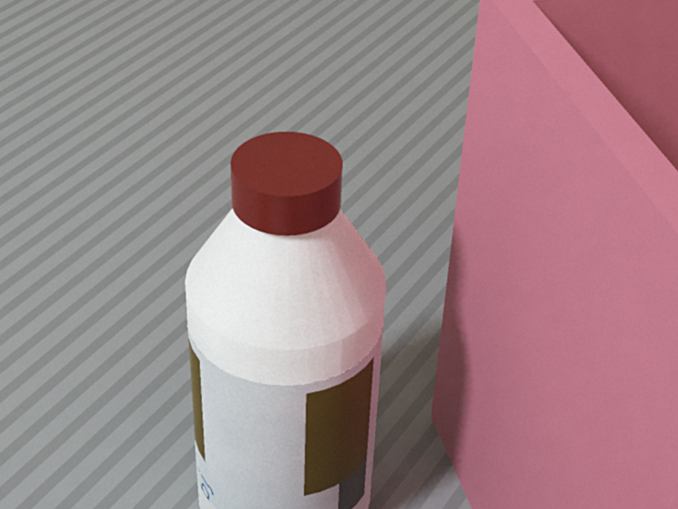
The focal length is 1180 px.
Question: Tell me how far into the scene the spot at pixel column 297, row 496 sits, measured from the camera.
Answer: 0.358 meters.

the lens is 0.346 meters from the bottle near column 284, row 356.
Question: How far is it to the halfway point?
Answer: 0.173 meters.

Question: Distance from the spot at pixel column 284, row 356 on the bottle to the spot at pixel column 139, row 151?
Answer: 0.277 meters.

